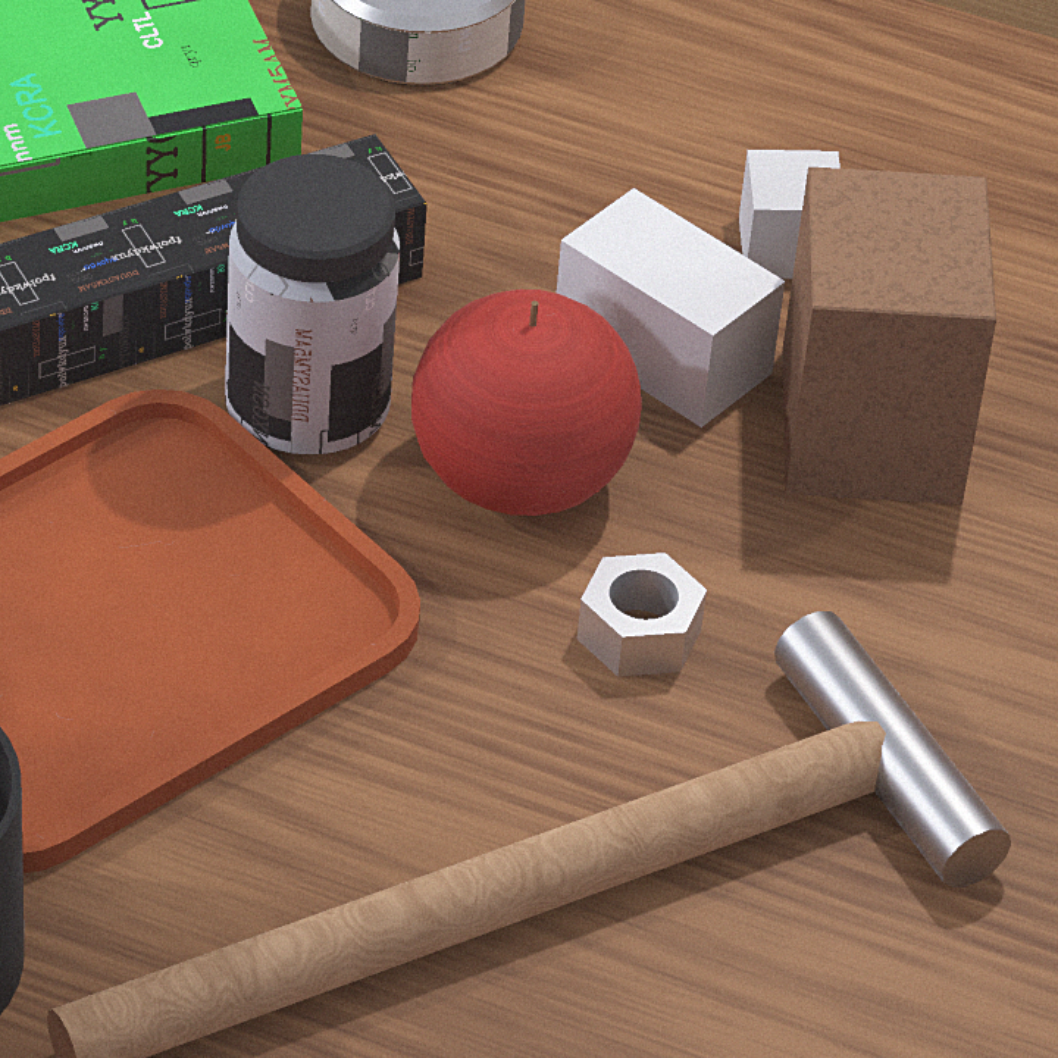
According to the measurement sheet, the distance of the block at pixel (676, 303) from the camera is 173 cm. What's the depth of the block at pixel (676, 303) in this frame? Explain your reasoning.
Distance from the camera ≈ 173.0 cm (from the question)
There's nothing to calculate: the depth is 173.0 cm.
